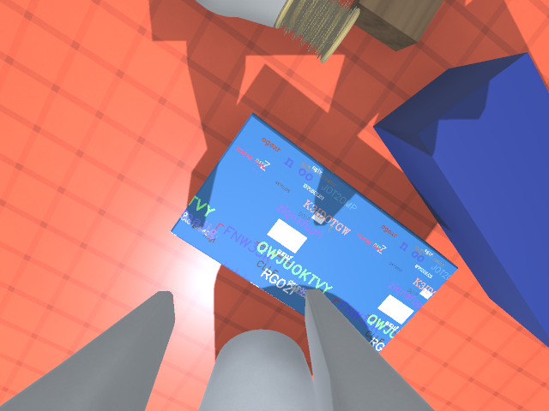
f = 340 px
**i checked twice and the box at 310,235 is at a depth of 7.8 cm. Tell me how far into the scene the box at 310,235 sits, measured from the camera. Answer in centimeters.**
Depth: 7.8 cm.

